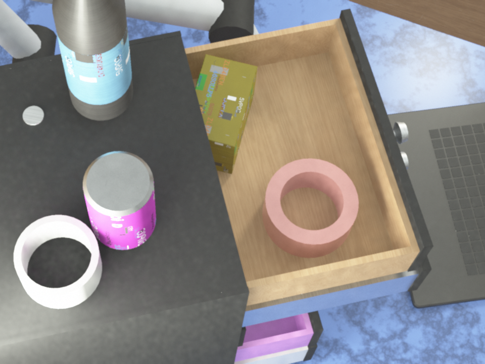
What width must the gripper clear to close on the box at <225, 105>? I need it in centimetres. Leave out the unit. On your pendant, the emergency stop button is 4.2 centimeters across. 5.7
